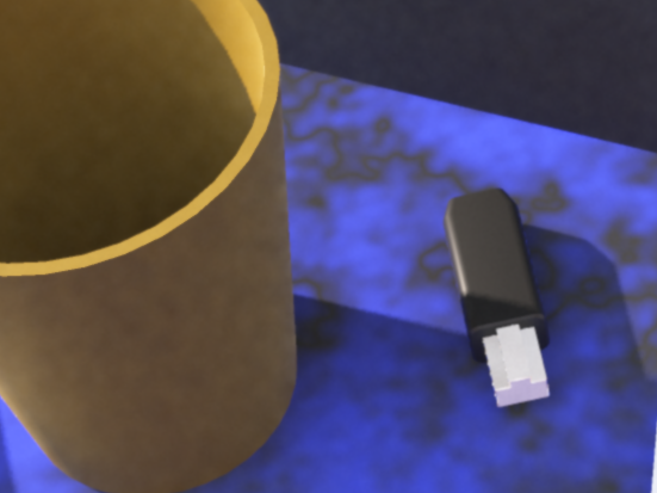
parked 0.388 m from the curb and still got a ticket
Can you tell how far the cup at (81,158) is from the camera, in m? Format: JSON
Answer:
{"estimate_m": 0.569}
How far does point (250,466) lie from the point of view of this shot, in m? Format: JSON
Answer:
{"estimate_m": 0.561}
